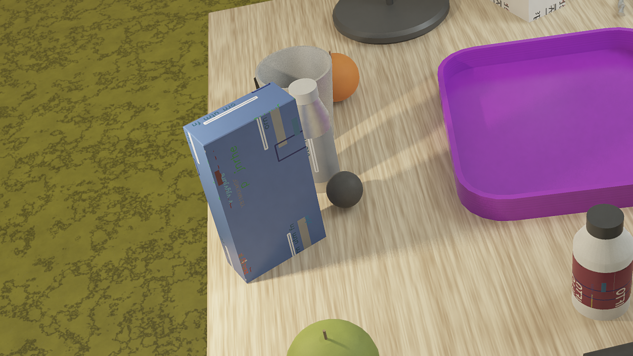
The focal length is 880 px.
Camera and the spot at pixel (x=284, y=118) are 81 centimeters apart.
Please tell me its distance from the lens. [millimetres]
810
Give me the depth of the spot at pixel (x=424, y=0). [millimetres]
1223
